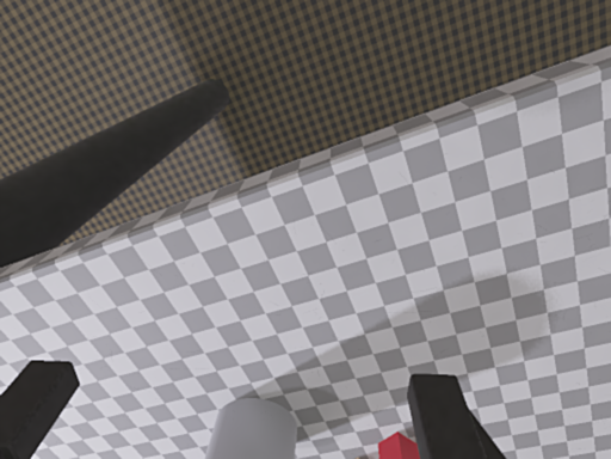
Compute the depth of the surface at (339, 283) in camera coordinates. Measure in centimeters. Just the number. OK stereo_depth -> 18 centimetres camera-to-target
18
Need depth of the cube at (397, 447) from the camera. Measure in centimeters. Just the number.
21.7
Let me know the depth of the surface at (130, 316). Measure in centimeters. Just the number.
19.7
